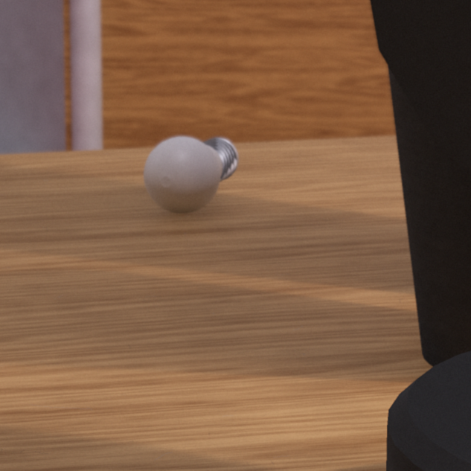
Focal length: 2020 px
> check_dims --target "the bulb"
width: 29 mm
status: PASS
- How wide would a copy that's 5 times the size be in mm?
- 145 mm.
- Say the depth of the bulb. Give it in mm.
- Roughly 787 mm.
